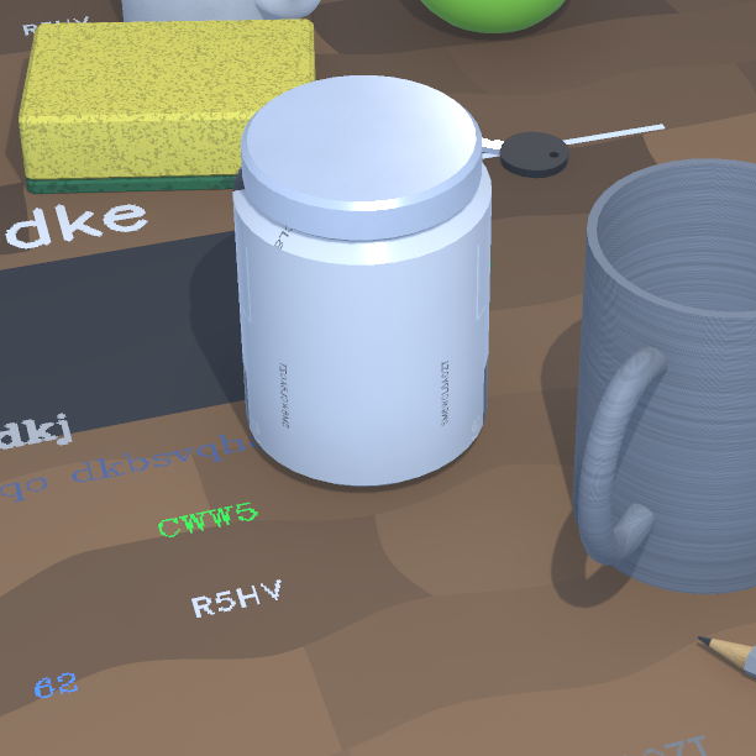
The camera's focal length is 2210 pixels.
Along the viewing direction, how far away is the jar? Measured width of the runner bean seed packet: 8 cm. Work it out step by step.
Real size: about 8.0 cm
Opposite edges: (239, 281), (489, 281)
Size in pixels = 489 - 239 = 250 px
Depth = focal length * real size / size in pixels = 2210 * 8.0 / 250 = 70.7 cm
